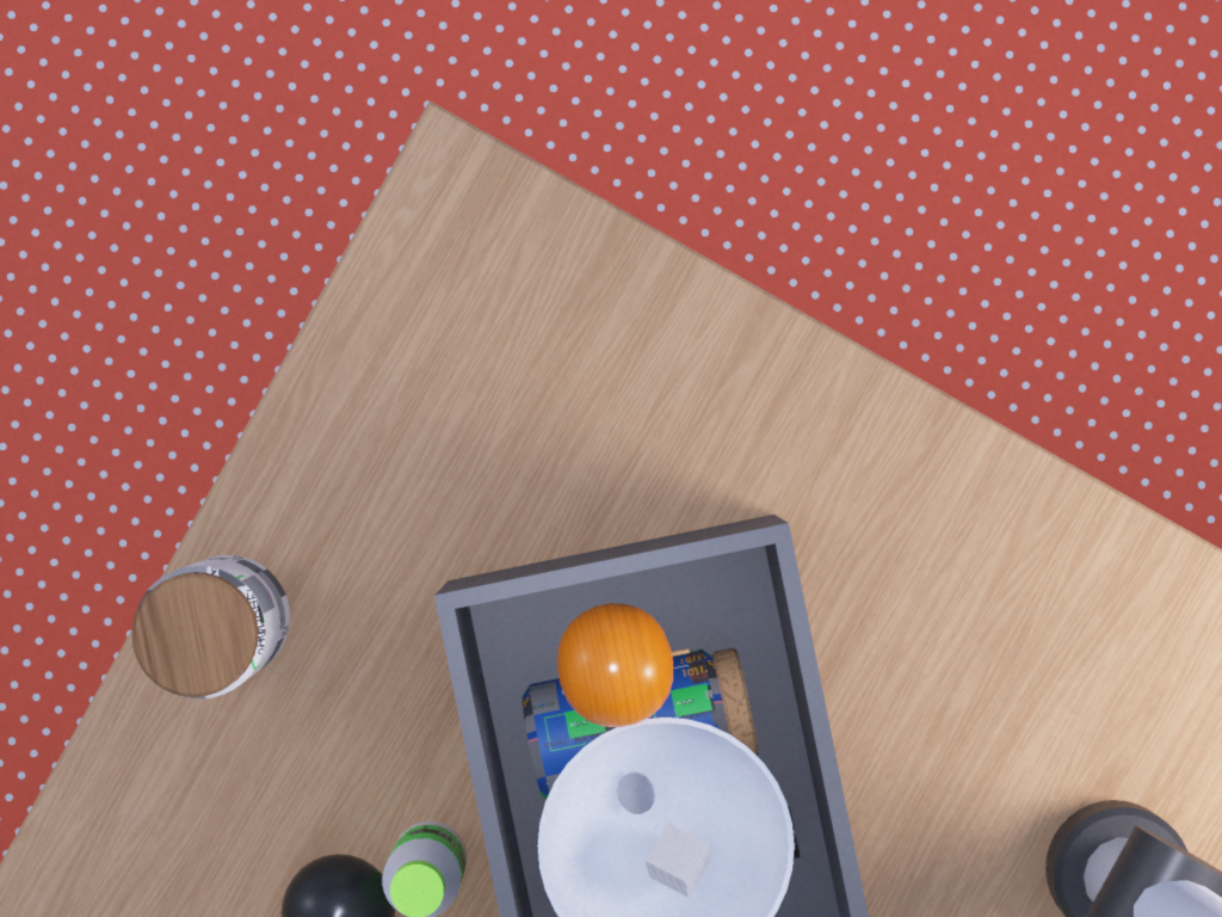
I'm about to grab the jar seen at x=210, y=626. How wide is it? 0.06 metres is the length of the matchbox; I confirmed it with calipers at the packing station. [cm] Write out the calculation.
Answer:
Distance ≈ 135.7 cm
Opposite edges: (182, 568), (239, 683)
Apparent size = √((239 − 182)² + (683 − 568)²) = 128 px
Focal length ≈ 2480 px
Real size = distance × apparent size ÷ focal length = 135.7 × 128 ÷ 2480 = 7.0 cm
